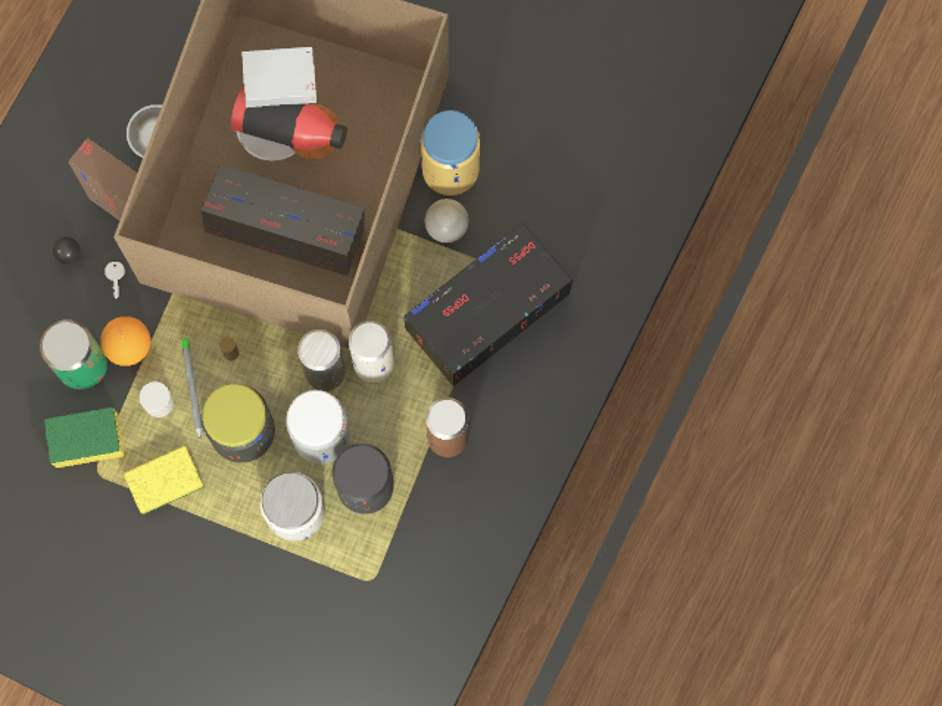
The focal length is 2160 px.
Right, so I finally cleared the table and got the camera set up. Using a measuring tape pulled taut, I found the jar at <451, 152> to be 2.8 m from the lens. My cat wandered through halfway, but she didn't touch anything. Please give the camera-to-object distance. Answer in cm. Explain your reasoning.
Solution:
Distance from the camera ≈ 280.0 cm (given)
No estimate is needed, so the answer is 280.0 cm.
